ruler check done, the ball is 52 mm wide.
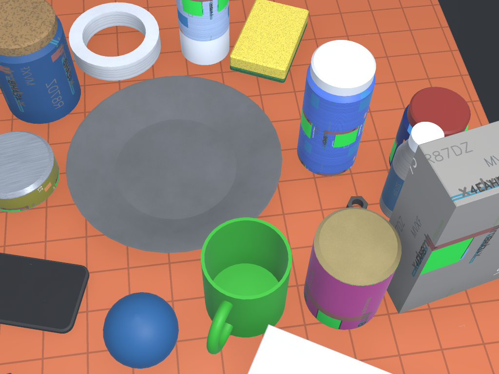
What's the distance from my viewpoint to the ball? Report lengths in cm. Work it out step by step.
Real size ~ 5.2 cm (as stated)
Endpoints: (113, 357), (167, 303)
Size in the image = sqrt((167 - 113)**2 + (357 - 303)**2) = 76 px
Focal length ~ 670 px
Depth = focal length * real size / size in the image = 670 * 5.2 / 76 = 45.8 cm
